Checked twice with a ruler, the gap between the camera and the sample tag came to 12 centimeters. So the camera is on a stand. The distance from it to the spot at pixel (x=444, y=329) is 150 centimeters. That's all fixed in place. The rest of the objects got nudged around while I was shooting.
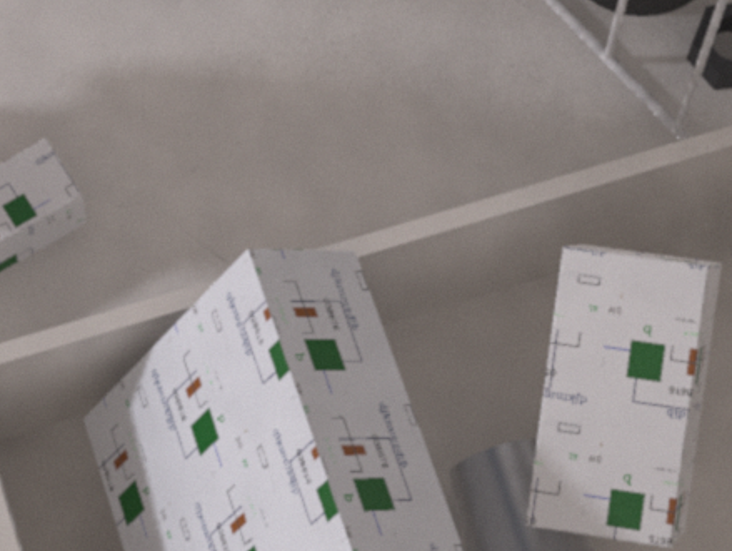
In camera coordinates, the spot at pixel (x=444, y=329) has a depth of 150 centimeters.
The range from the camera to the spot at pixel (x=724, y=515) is 147 centimeters.
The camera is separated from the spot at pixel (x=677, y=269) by 132 centimeters.
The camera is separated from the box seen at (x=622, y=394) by 133 centimeters.
